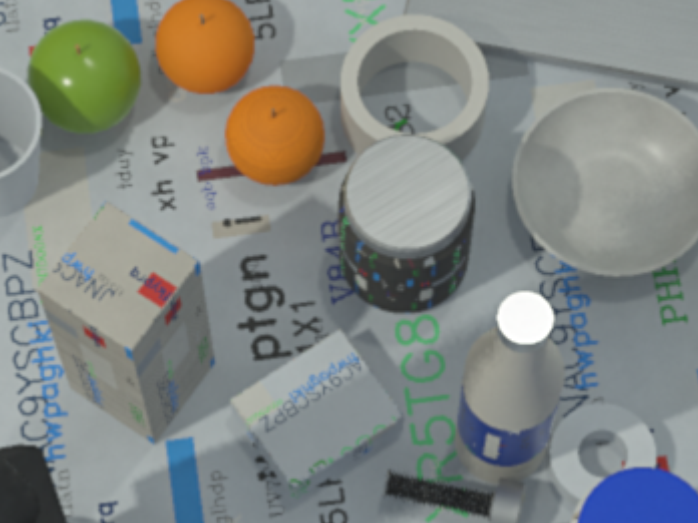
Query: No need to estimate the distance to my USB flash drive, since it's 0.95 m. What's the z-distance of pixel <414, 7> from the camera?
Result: 1.7 m
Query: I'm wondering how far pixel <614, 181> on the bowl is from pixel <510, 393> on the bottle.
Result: 0.27 m
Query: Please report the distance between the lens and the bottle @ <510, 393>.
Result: 1.44 m
